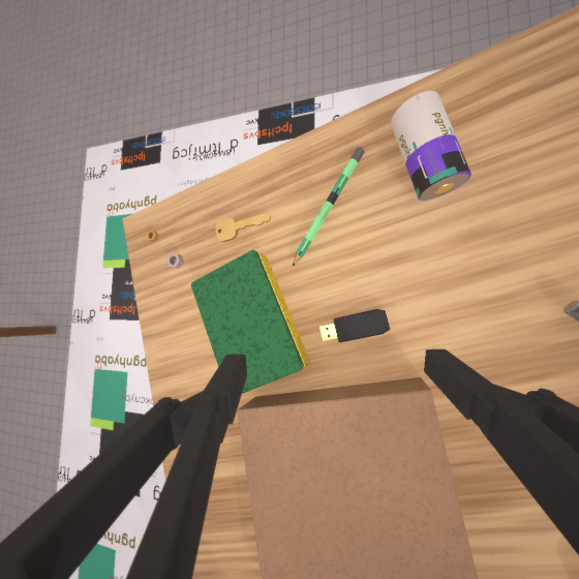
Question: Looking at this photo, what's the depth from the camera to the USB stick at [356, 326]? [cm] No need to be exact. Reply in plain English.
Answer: It's roughly 20 centimeters from the lens.

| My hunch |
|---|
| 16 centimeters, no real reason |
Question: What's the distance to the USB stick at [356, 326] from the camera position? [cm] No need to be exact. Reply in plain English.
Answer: Approximately 20 centimeters.

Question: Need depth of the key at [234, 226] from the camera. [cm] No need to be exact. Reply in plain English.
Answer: Somewhere near 24 centimeters.

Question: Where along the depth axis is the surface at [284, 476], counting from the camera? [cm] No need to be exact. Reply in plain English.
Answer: Estimated at 18 centimeters.

